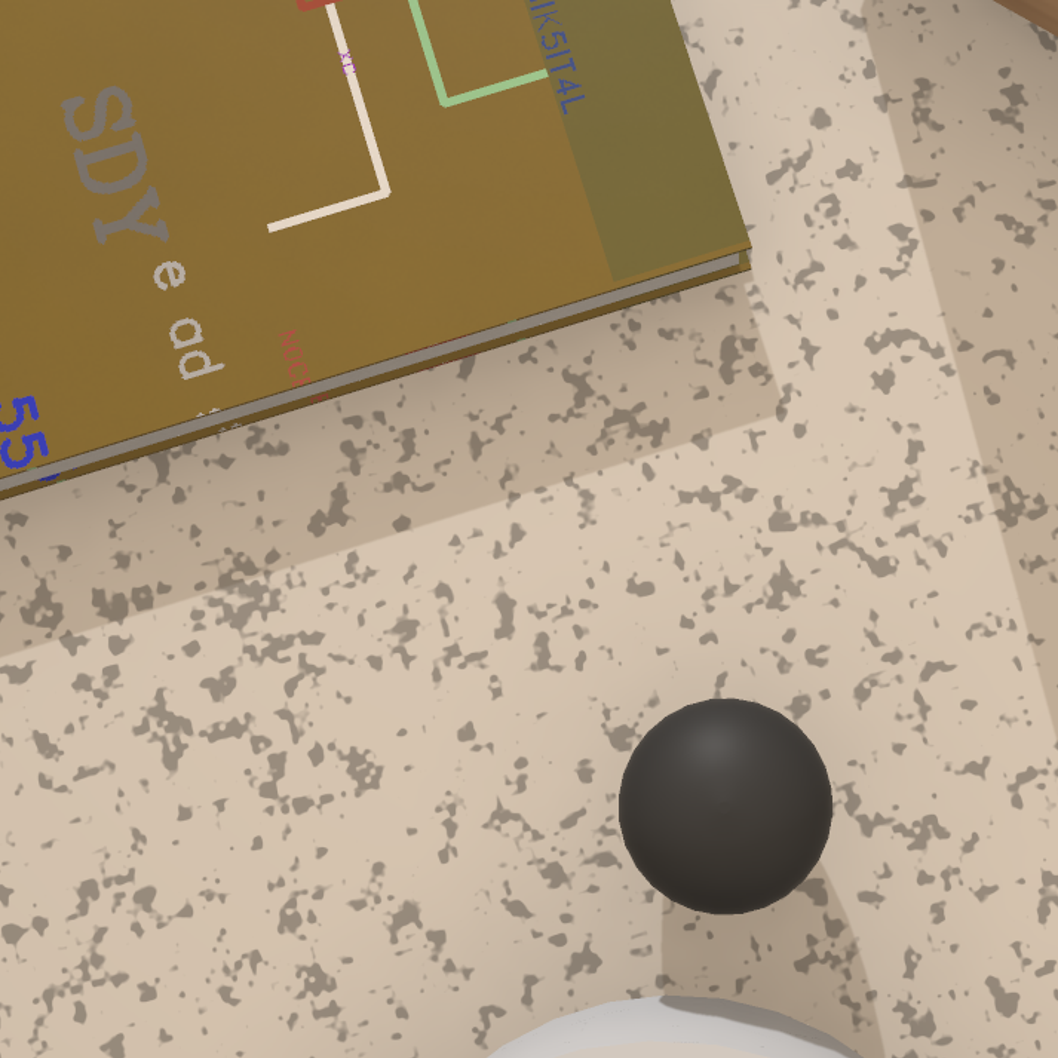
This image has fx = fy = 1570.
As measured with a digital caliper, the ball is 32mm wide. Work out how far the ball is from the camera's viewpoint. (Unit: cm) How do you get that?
Physical span = 3.2 cm (your figure)
Opposite edges: (619, 807), (831, 807)
Span in the image = 831 - 619 = 212 px
Depth = focal length * physical span / span in the image = 1570 * 3.2 / 212 = 23.7 cm
